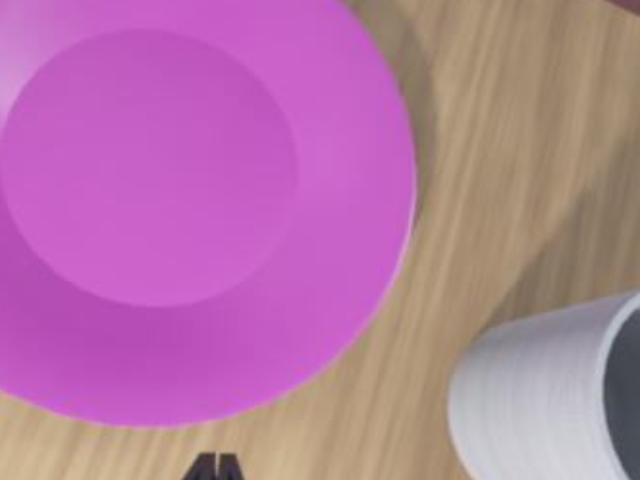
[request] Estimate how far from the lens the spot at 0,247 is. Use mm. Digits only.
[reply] 228
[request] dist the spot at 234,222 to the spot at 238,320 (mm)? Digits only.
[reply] 42
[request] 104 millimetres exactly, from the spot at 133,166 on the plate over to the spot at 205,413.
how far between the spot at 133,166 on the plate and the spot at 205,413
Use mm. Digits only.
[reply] 104
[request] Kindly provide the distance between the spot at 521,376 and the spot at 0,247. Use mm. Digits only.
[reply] 195
